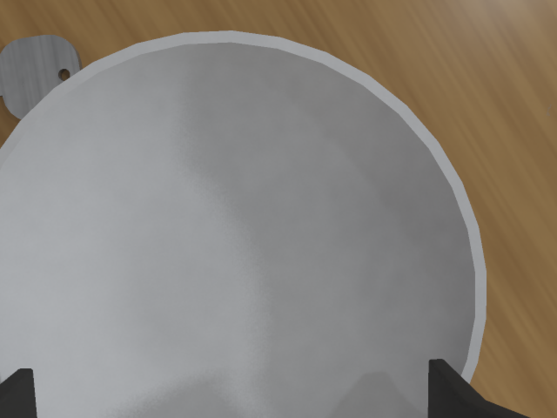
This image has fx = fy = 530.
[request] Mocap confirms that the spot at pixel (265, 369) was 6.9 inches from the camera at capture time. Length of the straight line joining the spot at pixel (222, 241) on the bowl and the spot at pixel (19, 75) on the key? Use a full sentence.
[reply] The distance from the spot at pixel (222, 241) on the bowl to the spot at pixel (19, 75) on the key is 3.3 inches.
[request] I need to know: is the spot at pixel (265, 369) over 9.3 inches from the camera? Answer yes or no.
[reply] No
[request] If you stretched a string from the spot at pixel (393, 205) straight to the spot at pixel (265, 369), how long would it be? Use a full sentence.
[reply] The direct distance between the spot at pixel (393, 205) and the spot at pixel (265, 369) works out to 2.7 inches.
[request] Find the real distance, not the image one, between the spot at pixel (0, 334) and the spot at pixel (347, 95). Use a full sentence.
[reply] The direct distance between the spot at pixel (0, 334) and the spot at pixel (347, 95) works out to 4.7 inches.
